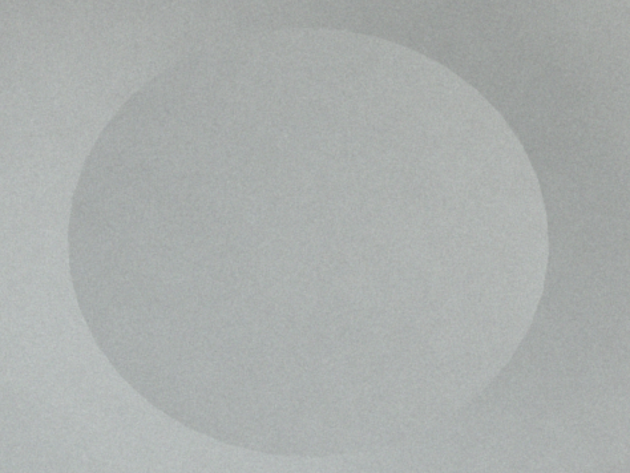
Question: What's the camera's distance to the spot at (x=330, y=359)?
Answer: 39.2cm

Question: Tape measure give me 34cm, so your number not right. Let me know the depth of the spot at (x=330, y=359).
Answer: 34cm

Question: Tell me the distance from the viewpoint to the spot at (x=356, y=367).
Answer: 33.9cm

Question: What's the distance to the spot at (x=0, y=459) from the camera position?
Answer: 31.5cm

